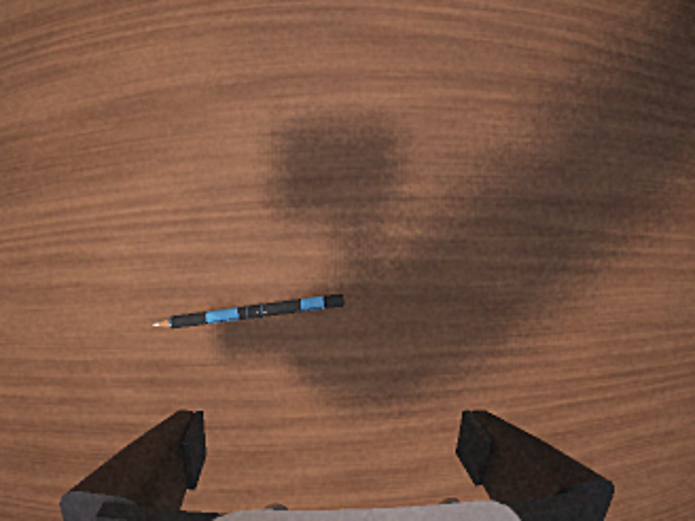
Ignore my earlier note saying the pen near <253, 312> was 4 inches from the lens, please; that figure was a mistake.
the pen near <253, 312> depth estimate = 10 inches
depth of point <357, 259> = 10 inches
